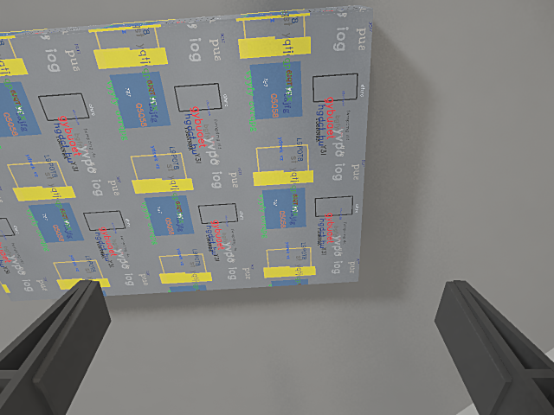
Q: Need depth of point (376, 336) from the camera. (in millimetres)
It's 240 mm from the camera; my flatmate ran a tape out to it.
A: 240
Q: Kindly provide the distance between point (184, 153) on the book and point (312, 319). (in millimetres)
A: 135
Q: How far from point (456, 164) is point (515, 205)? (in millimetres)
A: 42
